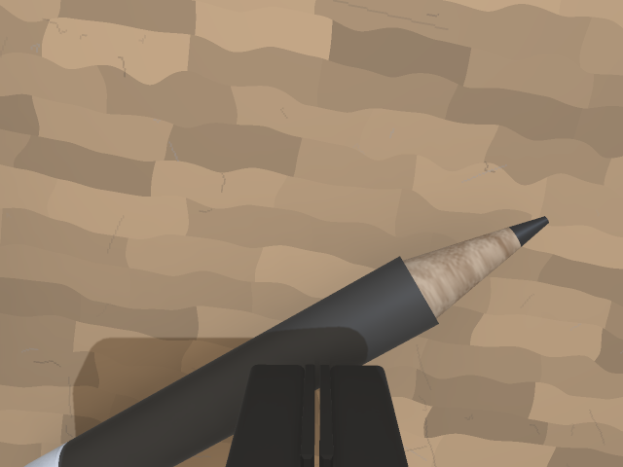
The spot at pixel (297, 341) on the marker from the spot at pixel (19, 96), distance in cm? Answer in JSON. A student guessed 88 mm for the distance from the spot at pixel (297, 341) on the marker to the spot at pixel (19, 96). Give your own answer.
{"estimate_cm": 8.3}

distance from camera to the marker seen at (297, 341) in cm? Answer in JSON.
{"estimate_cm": 12.4}

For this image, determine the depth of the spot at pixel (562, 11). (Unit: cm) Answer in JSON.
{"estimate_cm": 12.2}

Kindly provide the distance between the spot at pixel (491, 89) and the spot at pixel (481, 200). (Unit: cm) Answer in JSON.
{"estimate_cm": 2.6}

